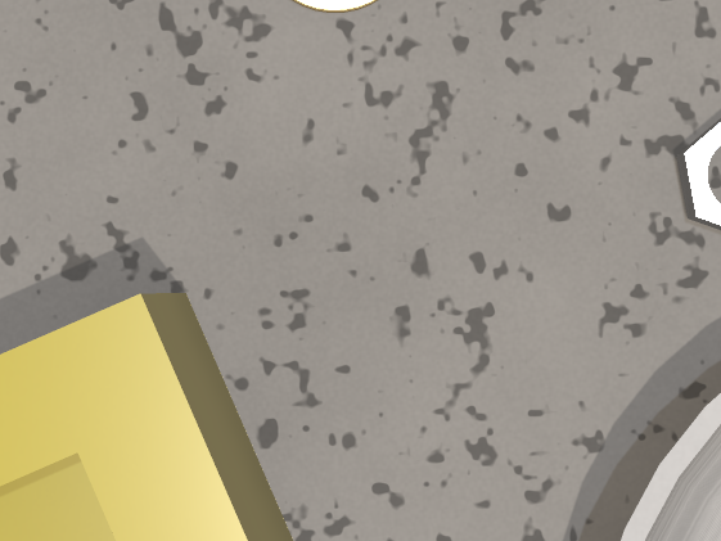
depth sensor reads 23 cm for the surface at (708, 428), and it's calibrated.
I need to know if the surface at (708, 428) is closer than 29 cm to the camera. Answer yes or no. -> yes
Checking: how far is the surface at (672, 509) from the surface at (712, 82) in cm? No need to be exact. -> 5
